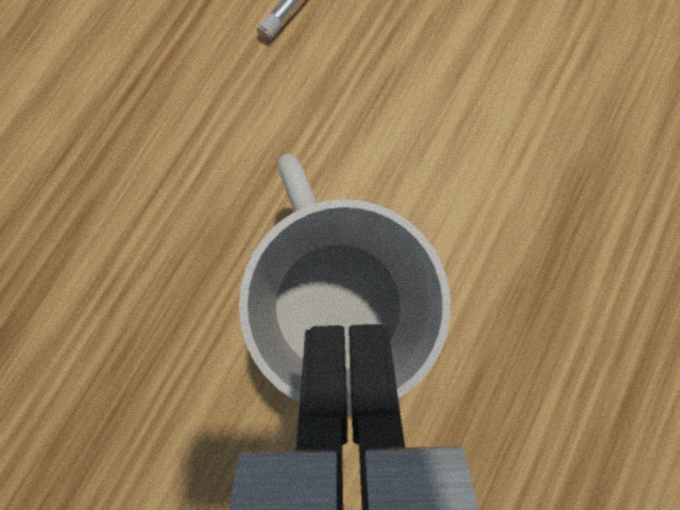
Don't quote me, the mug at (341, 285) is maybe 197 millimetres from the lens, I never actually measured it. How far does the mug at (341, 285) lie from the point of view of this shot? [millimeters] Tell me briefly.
About 231 millimetres from the camera.
